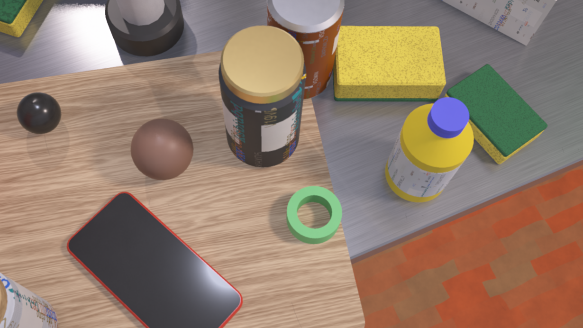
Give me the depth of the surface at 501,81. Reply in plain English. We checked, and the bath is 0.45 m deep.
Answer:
Along the camera's viewing axis, the surface at 501,81 is 0.621 m out.
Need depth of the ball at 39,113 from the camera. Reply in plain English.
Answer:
The ball at 39,113 sits 0.574 m from the camera.
